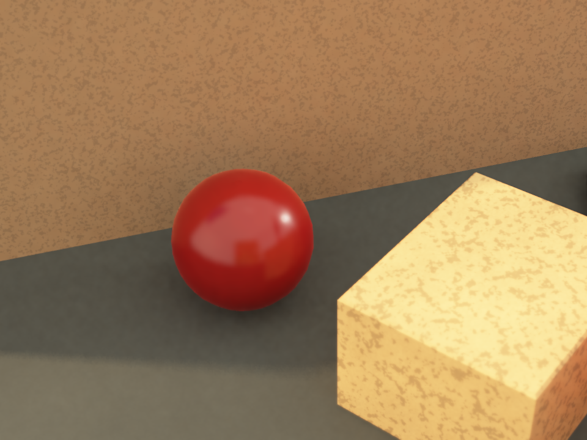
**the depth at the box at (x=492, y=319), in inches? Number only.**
10.7

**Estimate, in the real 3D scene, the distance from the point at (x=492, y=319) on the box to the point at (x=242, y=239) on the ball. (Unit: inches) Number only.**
3

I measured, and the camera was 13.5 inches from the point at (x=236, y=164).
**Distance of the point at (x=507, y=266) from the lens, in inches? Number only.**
10.8

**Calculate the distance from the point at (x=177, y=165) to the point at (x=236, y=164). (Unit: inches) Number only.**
0.8

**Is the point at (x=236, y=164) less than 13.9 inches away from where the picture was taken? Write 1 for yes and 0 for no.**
1

